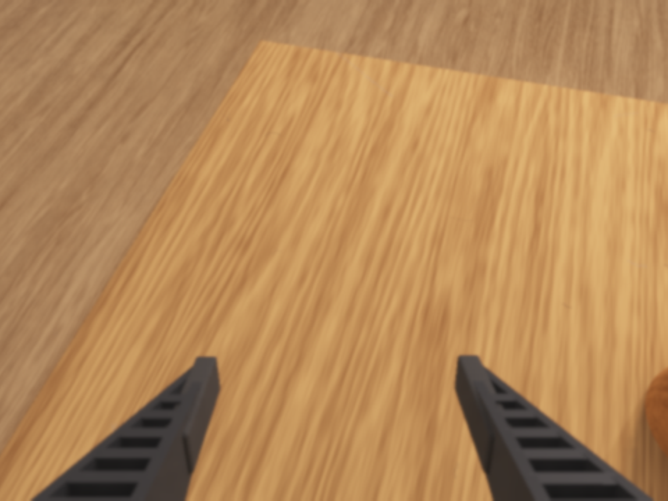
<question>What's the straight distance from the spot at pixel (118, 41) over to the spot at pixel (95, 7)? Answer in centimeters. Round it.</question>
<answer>~24 cm</answer>
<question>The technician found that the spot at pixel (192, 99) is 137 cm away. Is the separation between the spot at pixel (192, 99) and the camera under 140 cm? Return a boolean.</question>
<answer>True</answer>
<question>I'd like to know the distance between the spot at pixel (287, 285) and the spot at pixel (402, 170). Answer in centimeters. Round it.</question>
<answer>~9 cm</answer>
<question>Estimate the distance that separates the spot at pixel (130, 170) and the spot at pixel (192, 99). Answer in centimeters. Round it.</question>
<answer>~28 cm</answer>
